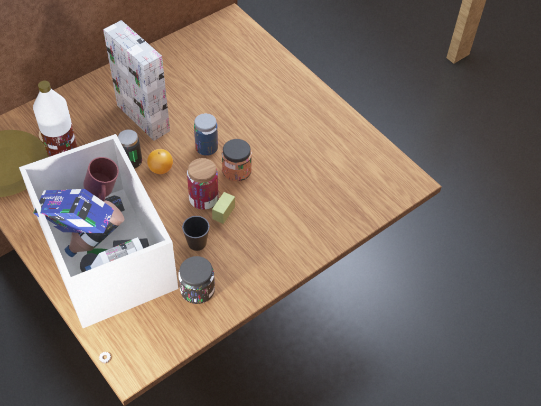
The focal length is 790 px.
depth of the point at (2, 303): 2.73 metres
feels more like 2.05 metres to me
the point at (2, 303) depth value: 2.73 metres
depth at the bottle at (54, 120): 2.1 metres
